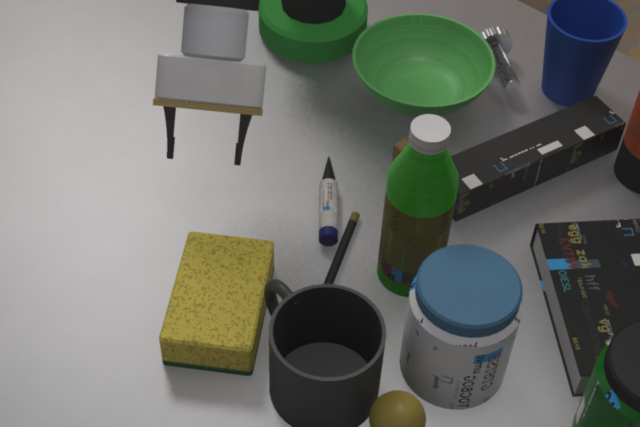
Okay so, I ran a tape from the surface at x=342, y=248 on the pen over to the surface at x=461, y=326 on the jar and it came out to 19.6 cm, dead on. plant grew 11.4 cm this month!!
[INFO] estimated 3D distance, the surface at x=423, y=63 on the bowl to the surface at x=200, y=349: 41.7 cm
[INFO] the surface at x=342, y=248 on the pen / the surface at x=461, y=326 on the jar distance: 19.6 cm
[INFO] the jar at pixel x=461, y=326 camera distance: 73.1 cm
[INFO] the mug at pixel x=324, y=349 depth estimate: 83.9 cm
